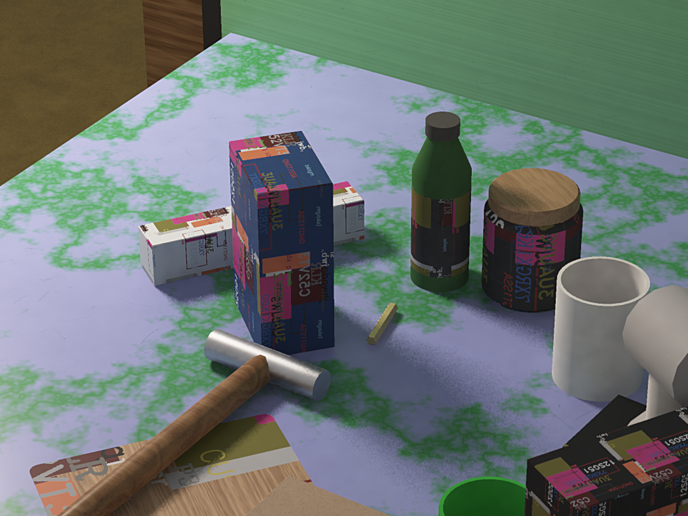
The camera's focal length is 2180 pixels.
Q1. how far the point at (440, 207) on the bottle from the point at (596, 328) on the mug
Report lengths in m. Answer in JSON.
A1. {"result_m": 0.2}

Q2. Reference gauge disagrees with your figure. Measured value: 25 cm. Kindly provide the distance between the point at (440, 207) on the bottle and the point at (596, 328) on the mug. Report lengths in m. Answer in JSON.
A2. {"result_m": 0.25}

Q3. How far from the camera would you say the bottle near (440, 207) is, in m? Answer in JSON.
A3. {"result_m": 2.3}

